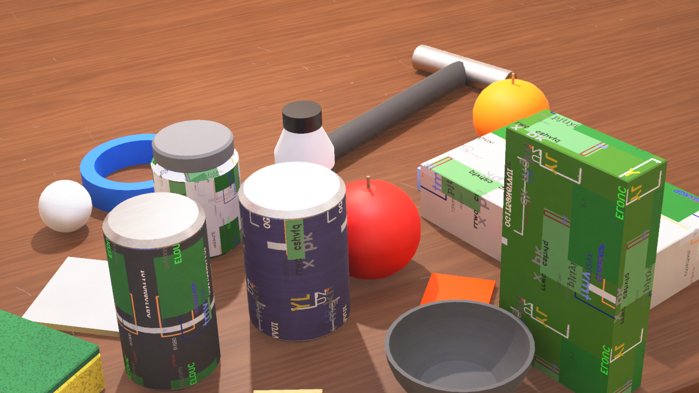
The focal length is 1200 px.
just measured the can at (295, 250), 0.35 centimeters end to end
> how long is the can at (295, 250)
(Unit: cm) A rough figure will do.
I think there's been a mix-up: it looks like 13 centimeters, not 0.35 centimeters.
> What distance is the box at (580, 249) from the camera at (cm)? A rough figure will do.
Approx. 74 centimeters.
